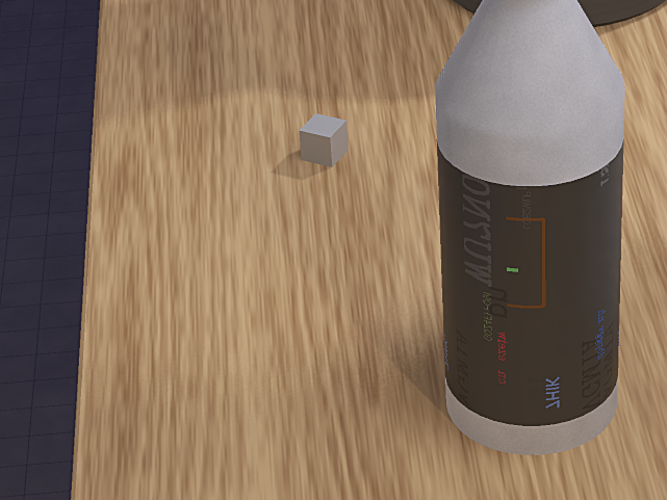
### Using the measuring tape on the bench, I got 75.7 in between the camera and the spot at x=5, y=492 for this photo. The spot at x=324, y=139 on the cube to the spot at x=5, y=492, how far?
around 44.7 in

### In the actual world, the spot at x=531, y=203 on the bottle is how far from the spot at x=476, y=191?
around 0.7 in

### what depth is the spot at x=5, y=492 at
75.7 in

